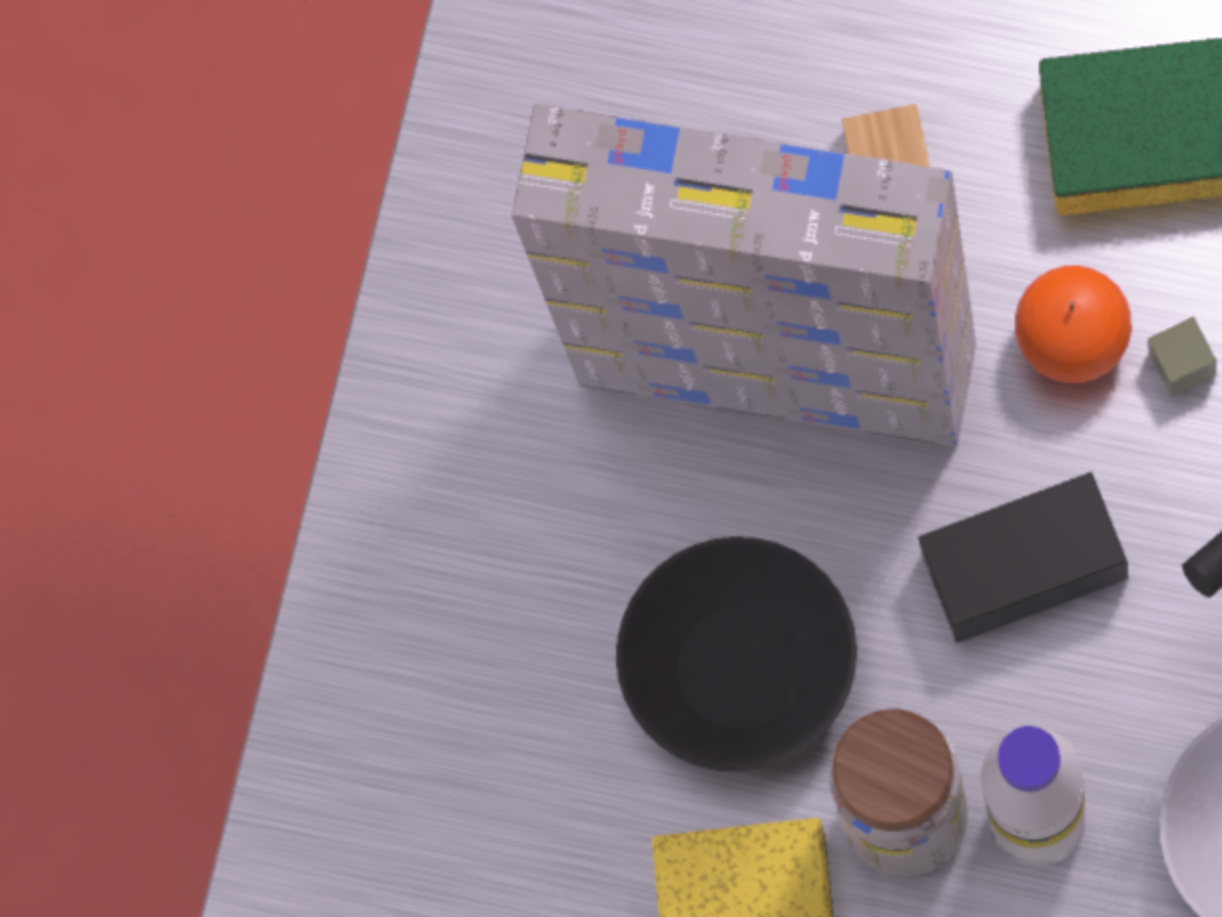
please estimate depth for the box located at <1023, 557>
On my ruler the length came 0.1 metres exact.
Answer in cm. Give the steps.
Real span ≈ 10.0 cm (your figure)
Edges: (935, 590), (1110, 524)
Apparent span = √((1110 - 935)² + (590 - 524)²) = 187 px
Focal length ≈ 5630 px
Distance from the camera = focal length × real span / apparent span = 5630 × 10.0 / 187 = 301.1 cm
